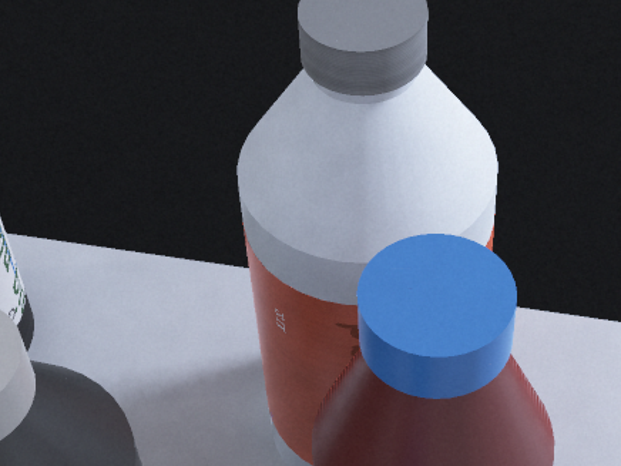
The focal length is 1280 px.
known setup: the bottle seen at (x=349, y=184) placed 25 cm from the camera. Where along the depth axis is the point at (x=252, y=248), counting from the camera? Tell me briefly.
27.5 cm from the camera.
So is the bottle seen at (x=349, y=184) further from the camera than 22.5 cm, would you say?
Yes
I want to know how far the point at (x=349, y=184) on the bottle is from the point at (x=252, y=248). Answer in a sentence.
It comes to 3.4 cm.
